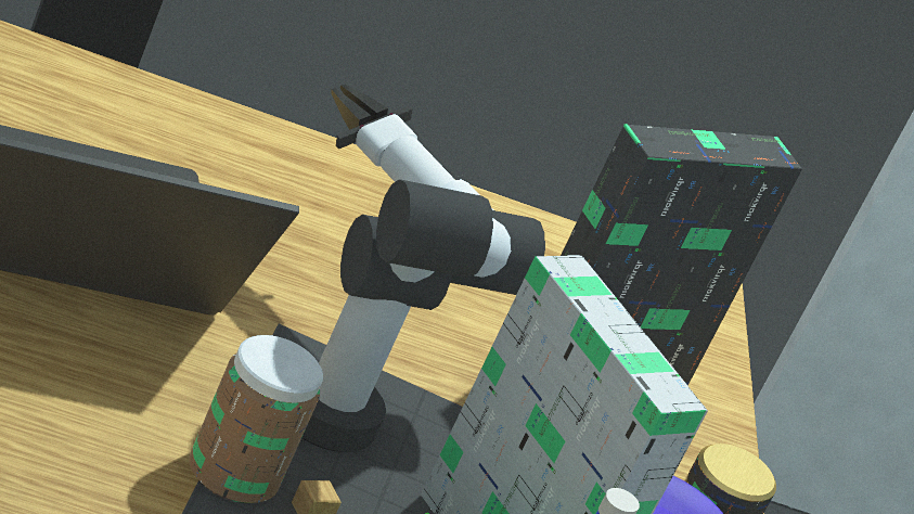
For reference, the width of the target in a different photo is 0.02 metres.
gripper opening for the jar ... 0.08 metres.
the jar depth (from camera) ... 2.74 metres.
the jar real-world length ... 0.15 metres.
